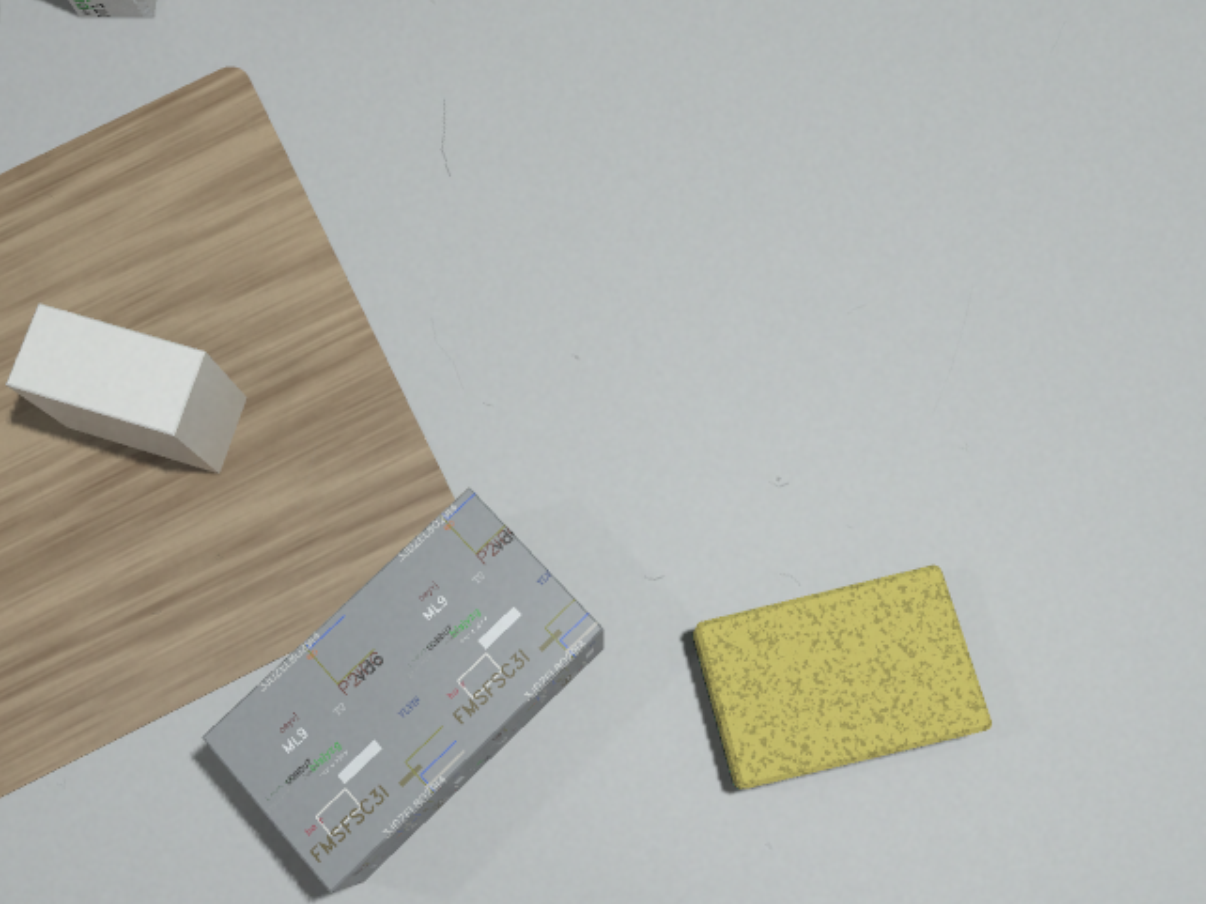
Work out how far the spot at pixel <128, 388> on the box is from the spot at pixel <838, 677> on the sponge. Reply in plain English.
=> My estimate is 29.1 cm.
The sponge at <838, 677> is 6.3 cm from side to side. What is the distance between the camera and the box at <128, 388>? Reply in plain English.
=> Depth: 60.2 cm.
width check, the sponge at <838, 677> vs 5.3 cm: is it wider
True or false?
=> true
